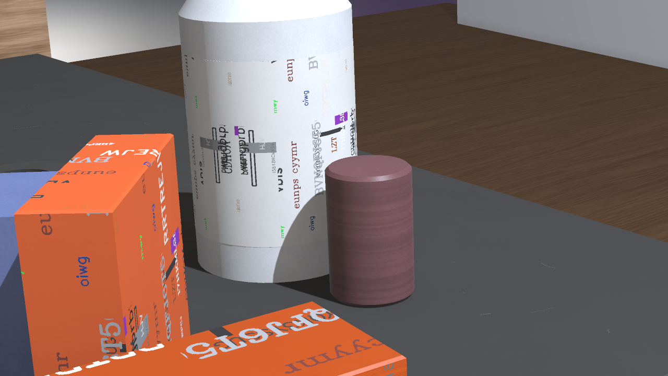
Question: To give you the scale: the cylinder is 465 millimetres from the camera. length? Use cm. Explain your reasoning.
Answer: Depth = 46.5 cm (your figure)
Opposite edges: (368, 155), (371, 306)
Size in the image = √((371 - 368)² + (306 - 155)²) = 151 px
Focal length ≈ 1150 px
Real size = depth · size in the image / focal length = 46.5 · 151 / 1150 = 6.1 cm
